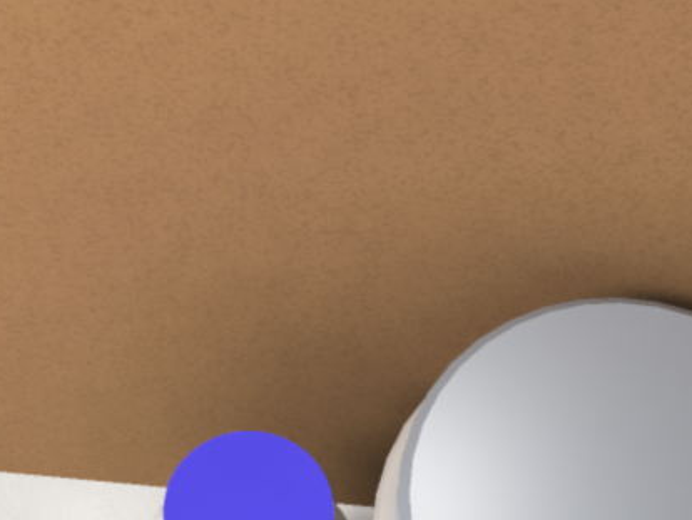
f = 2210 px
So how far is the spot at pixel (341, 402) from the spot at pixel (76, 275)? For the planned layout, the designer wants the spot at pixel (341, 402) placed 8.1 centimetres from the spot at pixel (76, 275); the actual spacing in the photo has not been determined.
6.9 centimetres
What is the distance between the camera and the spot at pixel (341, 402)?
45 centimetres
